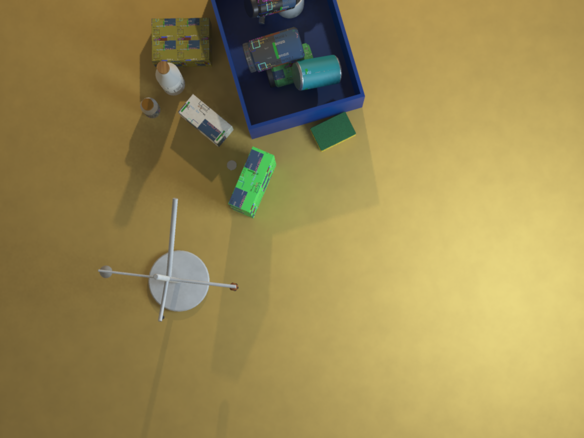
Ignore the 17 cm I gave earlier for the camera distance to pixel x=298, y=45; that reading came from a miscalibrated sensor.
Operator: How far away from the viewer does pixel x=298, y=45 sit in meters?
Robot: 3.02 m
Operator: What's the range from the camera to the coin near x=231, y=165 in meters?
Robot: 3.17 m
